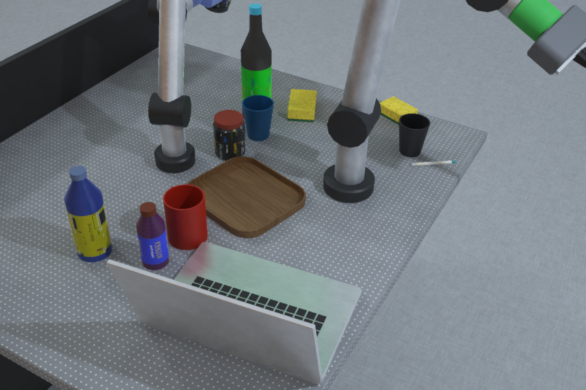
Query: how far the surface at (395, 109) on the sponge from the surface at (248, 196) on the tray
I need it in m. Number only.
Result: 0.495
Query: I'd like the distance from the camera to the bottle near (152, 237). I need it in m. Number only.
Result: 1.286
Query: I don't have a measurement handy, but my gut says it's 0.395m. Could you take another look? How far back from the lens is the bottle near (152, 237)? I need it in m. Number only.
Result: 1.286
